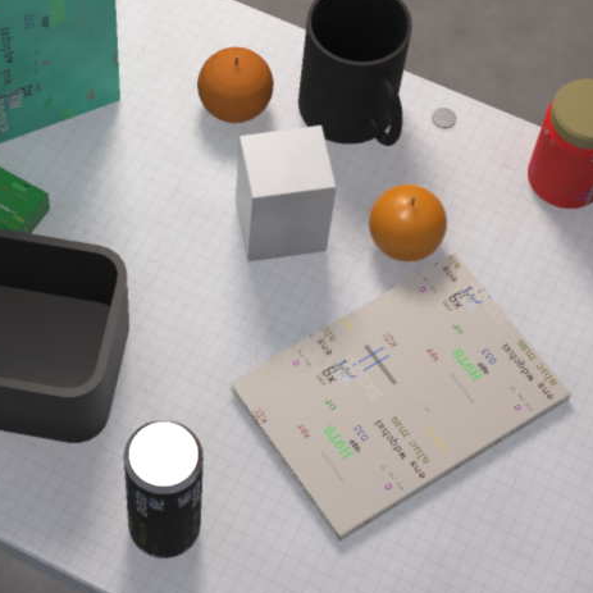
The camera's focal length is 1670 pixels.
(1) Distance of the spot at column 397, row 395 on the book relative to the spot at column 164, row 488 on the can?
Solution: I get 24.8 cm.
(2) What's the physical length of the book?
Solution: My estimate is 21.4 cm.
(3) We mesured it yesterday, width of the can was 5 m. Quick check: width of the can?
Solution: 5 m can't be right. It looks like about 5 cm.
